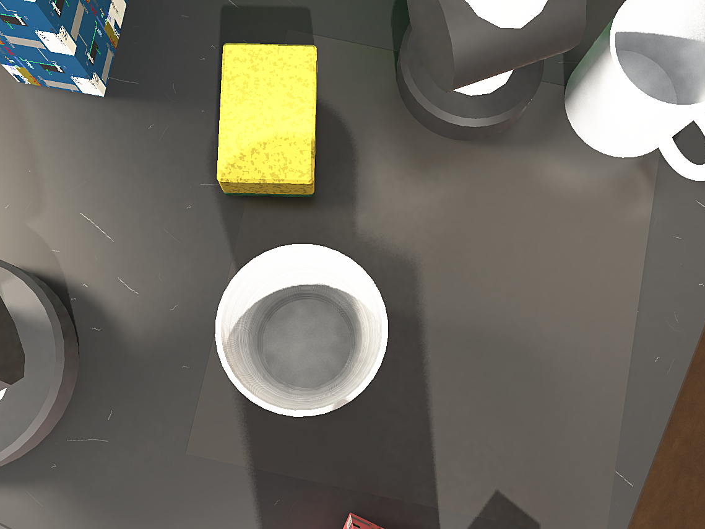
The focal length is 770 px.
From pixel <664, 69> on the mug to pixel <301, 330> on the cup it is 311 mm.
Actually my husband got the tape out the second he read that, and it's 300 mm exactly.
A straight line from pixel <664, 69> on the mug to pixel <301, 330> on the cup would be 300 mm long.
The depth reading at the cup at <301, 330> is 482 mm.
